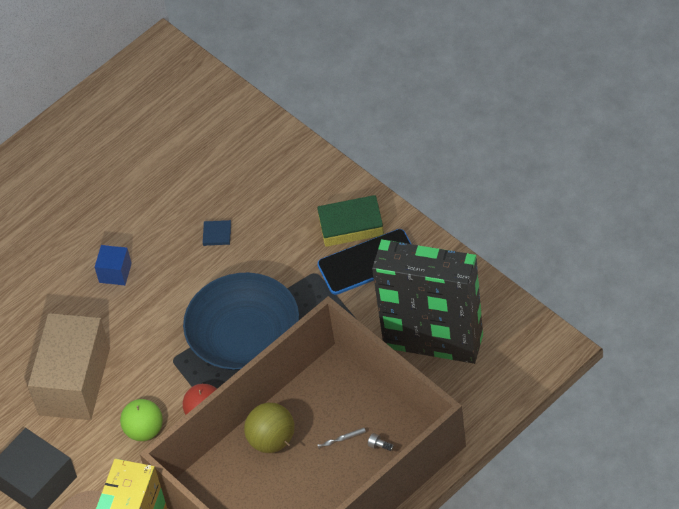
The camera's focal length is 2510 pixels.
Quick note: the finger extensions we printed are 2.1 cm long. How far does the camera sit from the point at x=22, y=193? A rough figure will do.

432 cm

